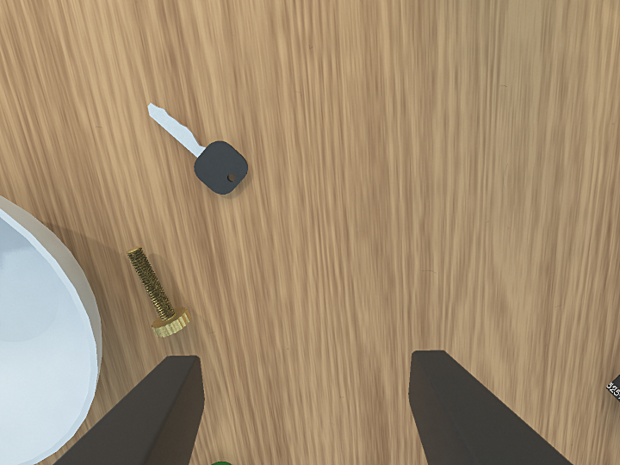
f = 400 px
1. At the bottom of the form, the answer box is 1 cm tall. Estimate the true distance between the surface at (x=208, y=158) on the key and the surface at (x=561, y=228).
About 17.8 cm apart.
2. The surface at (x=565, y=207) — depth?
It's about 19.9 cm away.
